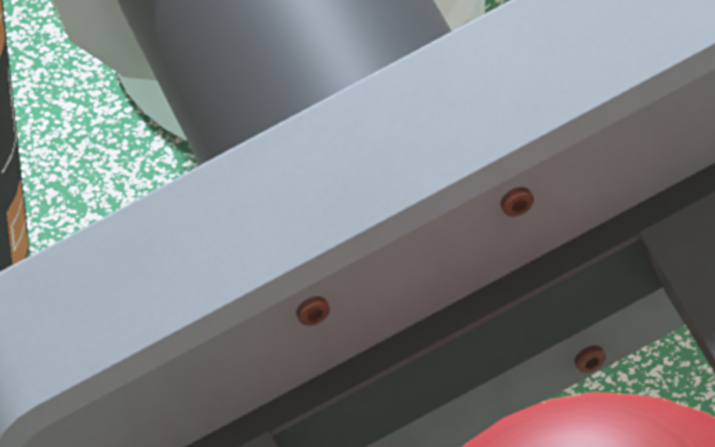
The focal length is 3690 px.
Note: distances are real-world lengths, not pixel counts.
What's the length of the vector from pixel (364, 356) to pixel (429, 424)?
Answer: 25 millimetres.
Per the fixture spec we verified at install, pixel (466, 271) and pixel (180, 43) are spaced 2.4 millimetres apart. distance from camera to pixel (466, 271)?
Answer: 551 millimetres.
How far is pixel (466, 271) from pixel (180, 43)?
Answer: It looks closer to 68 millimetres, so I'd double-check that 2.4 millimetres.
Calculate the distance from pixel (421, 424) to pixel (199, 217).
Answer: 52 millimetres.
